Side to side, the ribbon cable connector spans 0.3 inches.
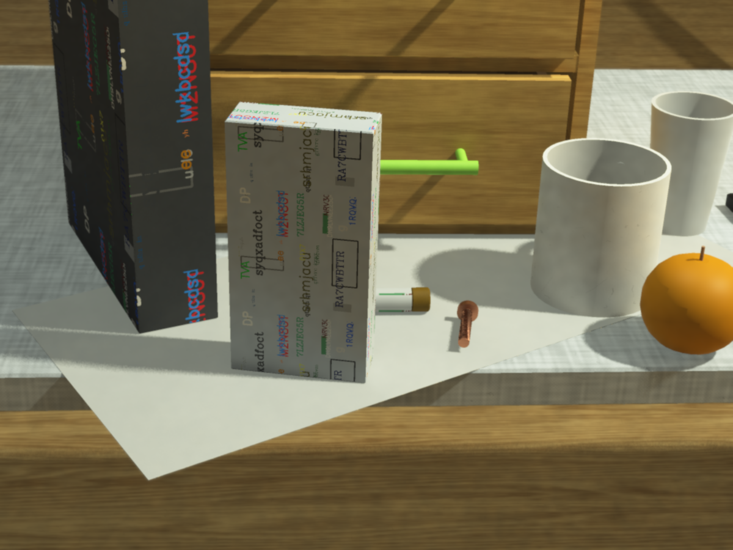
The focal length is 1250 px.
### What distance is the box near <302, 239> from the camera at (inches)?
30.6 inches.

